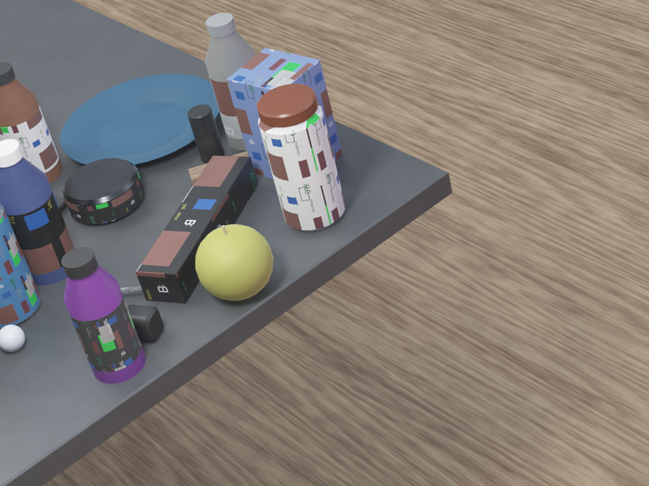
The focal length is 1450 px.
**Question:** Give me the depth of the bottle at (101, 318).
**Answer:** roughly 1.31 m

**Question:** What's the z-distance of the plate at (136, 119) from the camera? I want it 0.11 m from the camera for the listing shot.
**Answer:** roughly 1.72 m

